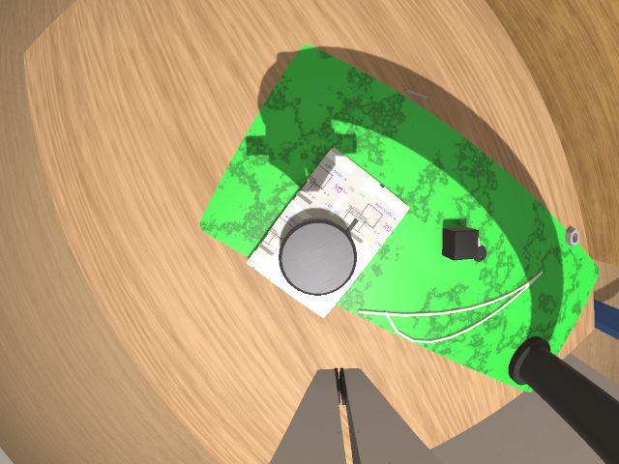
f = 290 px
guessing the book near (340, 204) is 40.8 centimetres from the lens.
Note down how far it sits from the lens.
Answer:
approximately 33.8 centimetres
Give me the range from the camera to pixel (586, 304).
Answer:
approximately 37.3 centimetres
